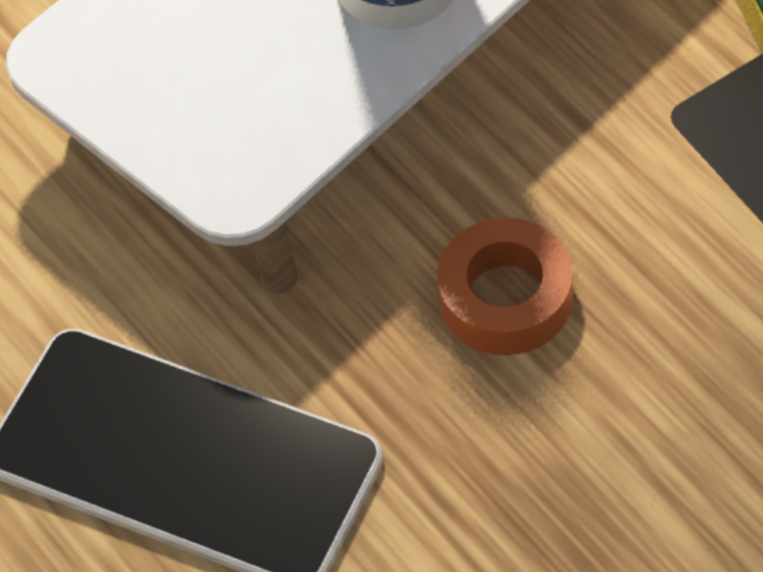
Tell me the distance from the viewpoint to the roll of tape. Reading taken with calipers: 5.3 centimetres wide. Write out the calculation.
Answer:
Actual size = 5.3 cm (given)
Edge pixels: (438, 286), (572, 286)
Size in the image = 572 - 438 = 134 px
Focal length ~ 2350 px
Distance = focal length * actual size / size in the image = 2350 * 5.3 / 134 = 92.9 cm
